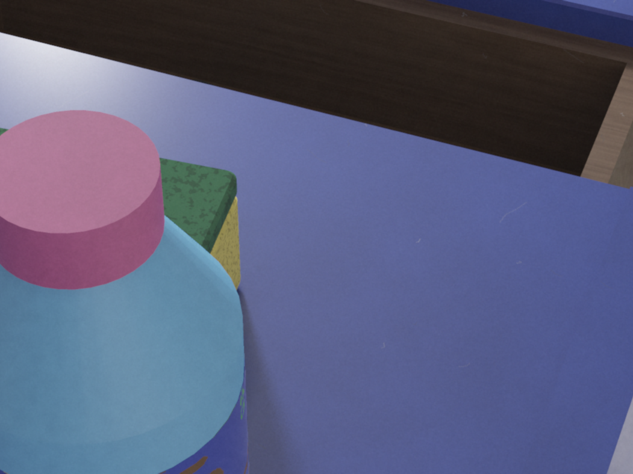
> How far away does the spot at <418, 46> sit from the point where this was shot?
The spot at <418, 46> sits about 59.2cm away.
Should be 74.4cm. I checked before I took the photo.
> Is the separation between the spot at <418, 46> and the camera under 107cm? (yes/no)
Yes
